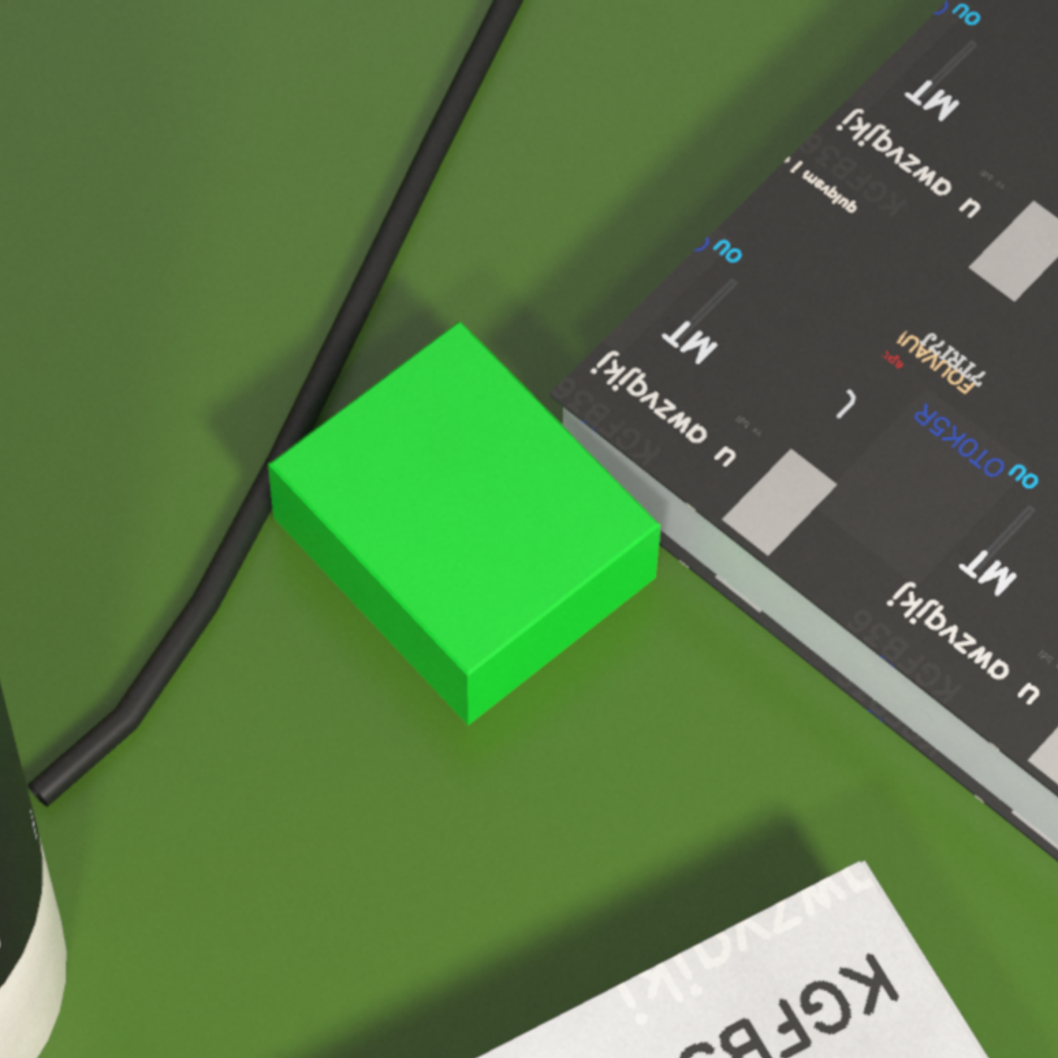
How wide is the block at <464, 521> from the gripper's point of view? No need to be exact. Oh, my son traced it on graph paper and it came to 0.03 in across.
0.03 in can't be right. It looks like about 2 in.
